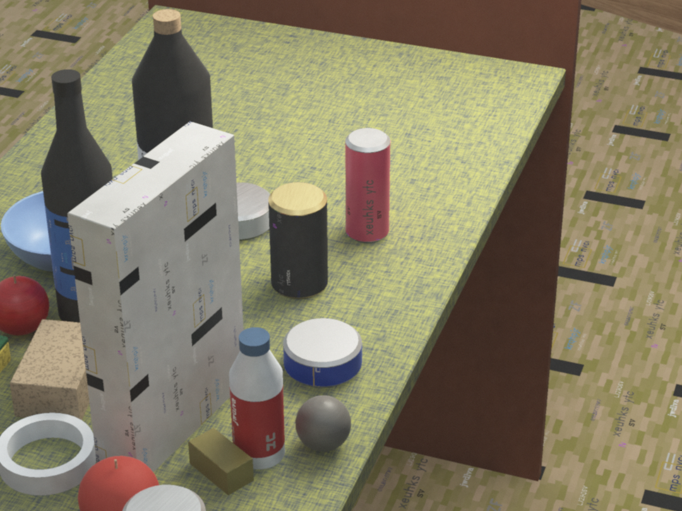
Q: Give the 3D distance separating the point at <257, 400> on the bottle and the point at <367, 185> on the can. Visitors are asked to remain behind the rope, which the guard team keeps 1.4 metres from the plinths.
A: 0.42 metres
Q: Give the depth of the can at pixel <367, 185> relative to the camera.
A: 1.94 metres
